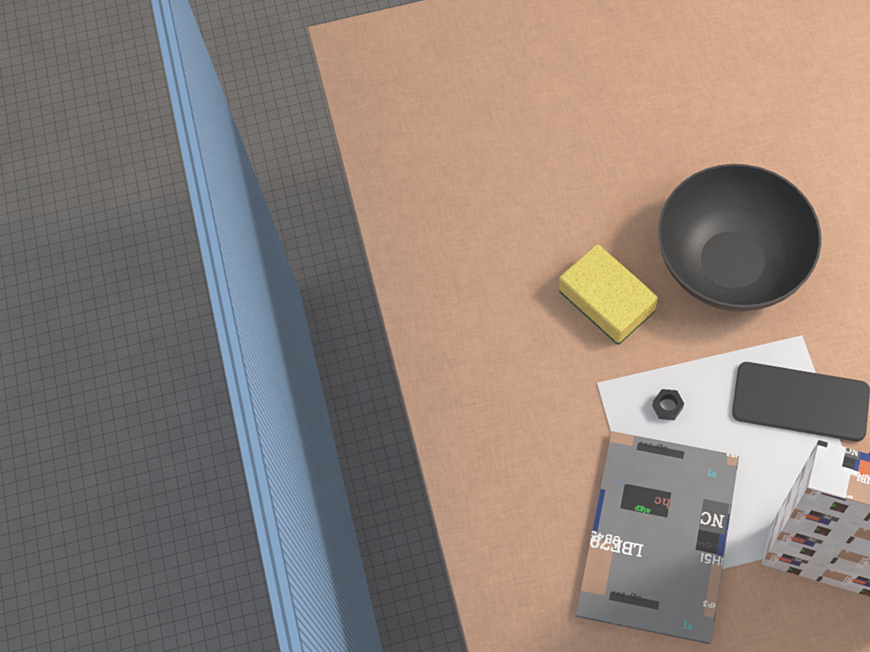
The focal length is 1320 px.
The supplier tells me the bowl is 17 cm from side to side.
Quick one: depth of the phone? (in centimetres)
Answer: 136 cm
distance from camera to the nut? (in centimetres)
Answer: 137 cm
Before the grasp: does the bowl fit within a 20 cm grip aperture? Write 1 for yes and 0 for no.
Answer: 1
